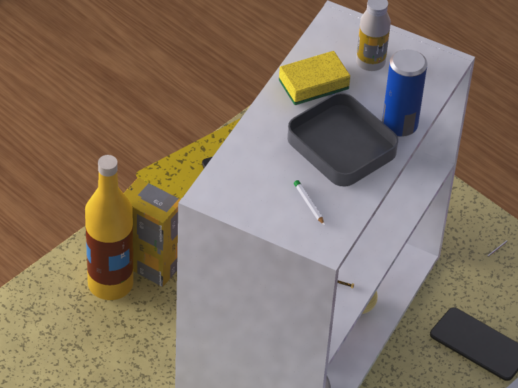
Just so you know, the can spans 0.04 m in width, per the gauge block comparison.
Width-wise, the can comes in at 0.04 m.
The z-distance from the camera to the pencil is 2.23 m.
